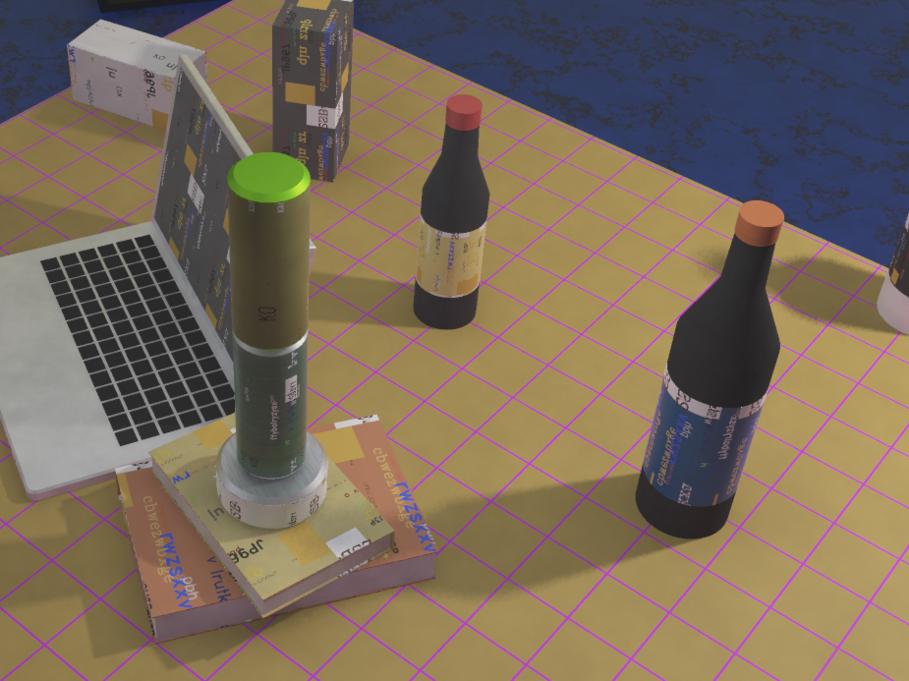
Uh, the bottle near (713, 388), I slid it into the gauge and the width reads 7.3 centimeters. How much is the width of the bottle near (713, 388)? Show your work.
True size = 7.3 cm (as stated)
Answer: 7.3 cm
